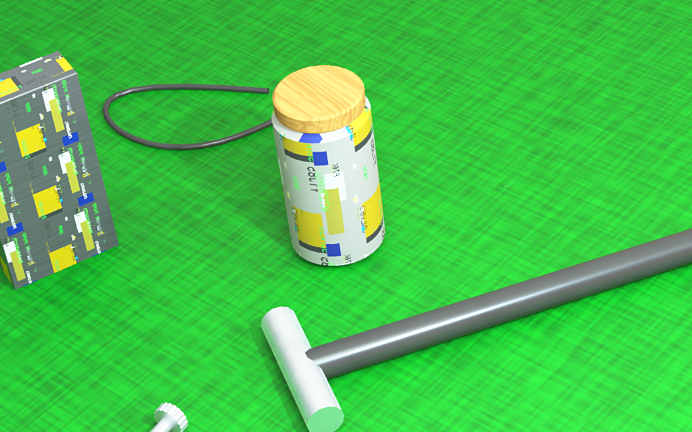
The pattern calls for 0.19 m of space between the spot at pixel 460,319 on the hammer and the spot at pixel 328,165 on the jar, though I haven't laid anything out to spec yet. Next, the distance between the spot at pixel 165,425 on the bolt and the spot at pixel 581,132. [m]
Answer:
0.45
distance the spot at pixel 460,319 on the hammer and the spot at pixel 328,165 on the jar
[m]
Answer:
0.15
